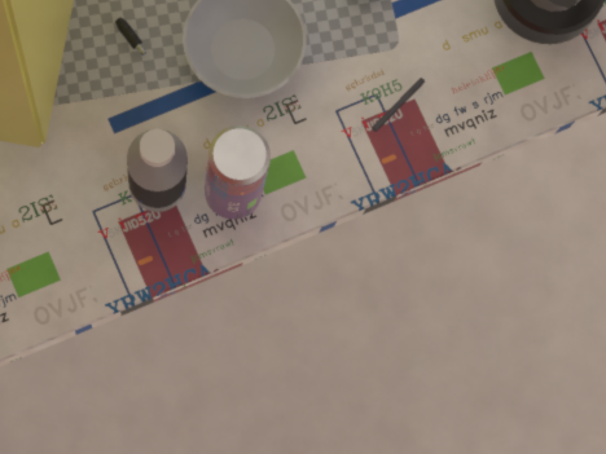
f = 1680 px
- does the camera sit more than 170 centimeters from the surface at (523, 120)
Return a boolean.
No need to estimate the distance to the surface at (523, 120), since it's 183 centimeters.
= True.
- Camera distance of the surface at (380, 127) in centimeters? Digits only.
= 181
